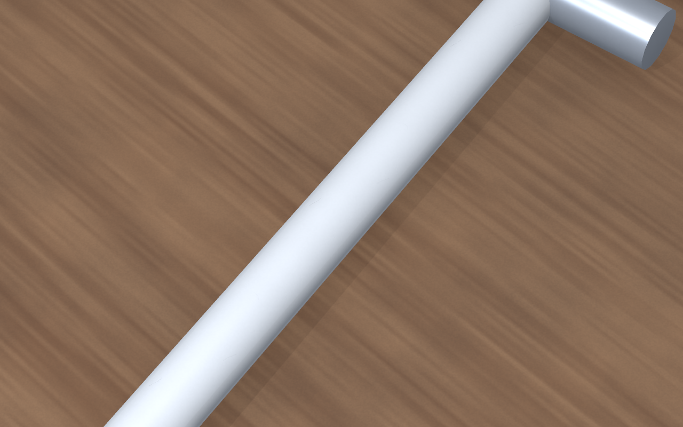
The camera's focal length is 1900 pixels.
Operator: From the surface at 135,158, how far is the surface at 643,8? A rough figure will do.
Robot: 8in
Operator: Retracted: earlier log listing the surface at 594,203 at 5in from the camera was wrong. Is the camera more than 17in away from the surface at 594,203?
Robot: yes
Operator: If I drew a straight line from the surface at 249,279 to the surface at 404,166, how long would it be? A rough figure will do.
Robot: 3in
